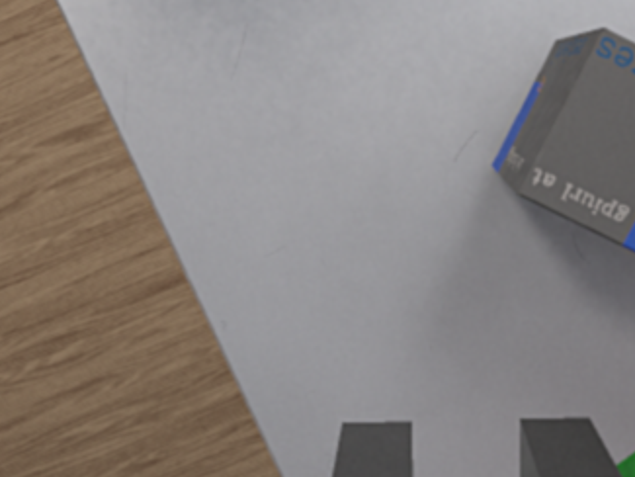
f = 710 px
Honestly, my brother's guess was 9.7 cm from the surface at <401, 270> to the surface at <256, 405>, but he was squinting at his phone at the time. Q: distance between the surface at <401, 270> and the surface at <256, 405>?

around 7.1 cm

